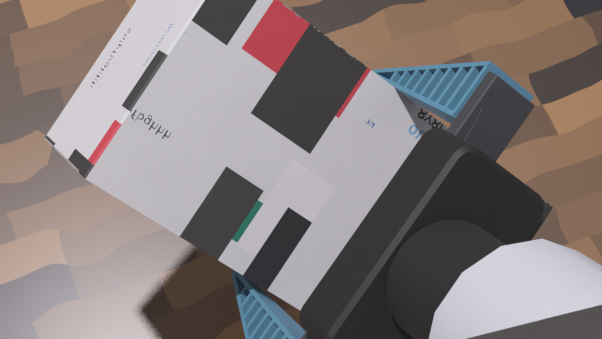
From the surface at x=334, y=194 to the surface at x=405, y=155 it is 1.3 inches.
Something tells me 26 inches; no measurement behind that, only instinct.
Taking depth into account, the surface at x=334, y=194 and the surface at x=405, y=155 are 1.3 inches apart.
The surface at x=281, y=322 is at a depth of 18.6 inches.
